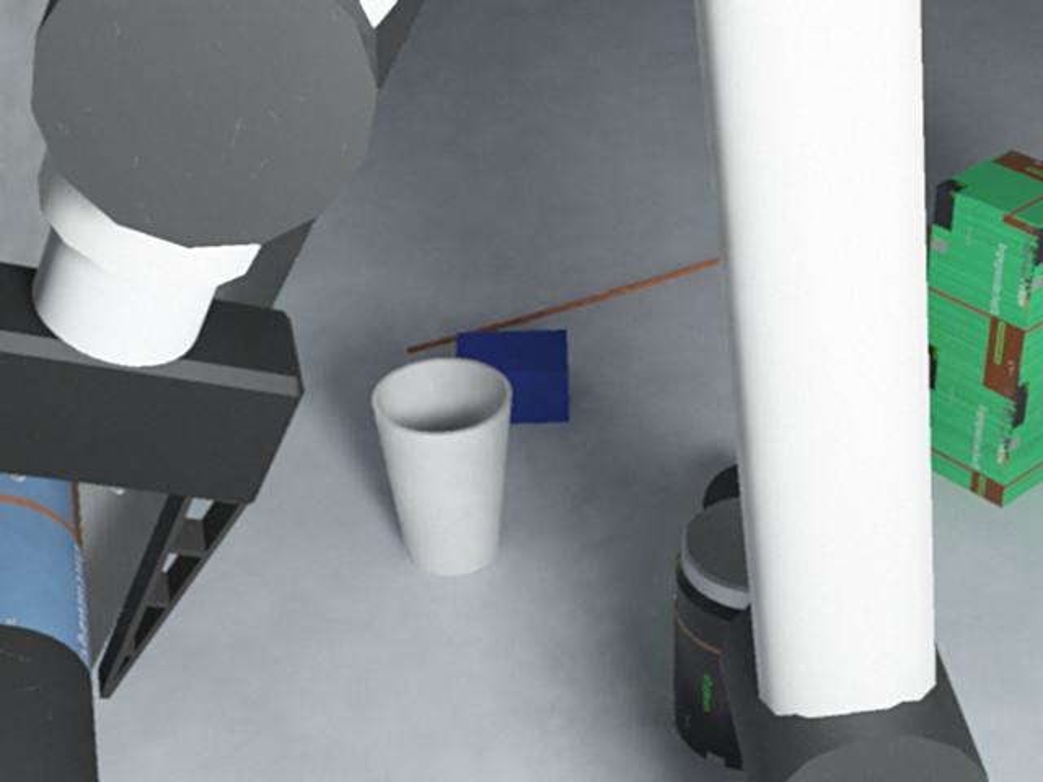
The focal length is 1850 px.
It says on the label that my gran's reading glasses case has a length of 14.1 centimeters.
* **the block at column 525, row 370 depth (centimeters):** 125.8
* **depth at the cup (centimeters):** 108.6
